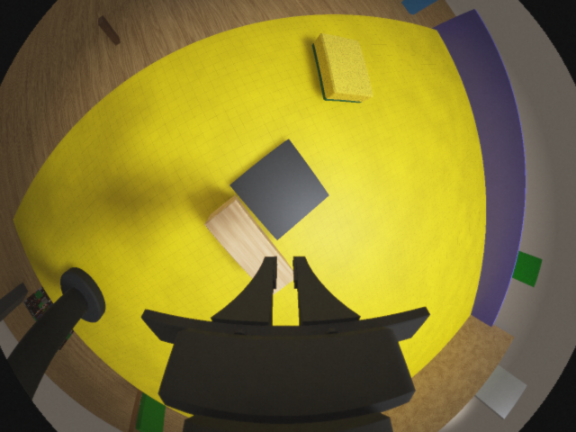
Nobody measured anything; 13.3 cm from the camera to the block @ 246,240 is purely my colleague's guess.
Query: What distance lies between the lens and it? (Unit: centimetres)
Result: About 17.3 cm.
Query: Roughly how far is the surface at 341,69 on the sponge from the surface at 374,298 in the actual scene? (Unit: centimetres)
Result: Somewhere around 35.6 cm.
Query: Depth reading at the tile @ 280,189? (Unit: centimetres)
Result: I'd say 21.7 cm.
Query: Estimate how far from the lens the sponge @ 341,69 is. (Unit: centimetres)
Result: Somewhere near 18.3 cm.
